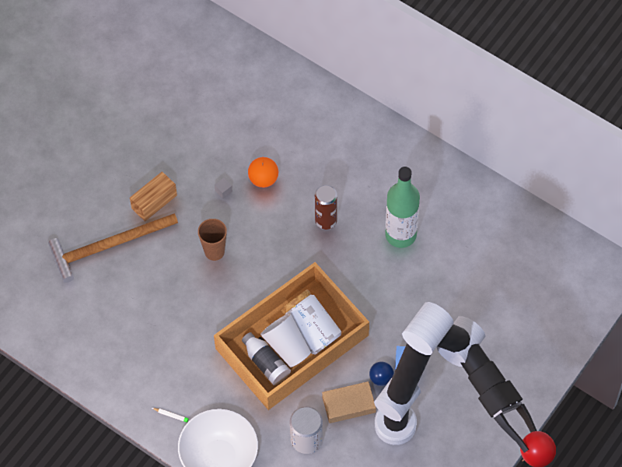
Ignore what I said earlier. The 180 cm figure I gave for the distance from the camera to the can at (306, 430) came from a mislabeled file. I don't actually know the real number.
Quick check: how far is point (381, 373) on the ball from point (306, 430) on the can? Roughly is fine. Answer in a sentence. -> That's roughly 24 cm.
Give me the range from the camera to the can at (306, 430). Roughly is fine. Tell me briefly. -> Maybe 442 cm.
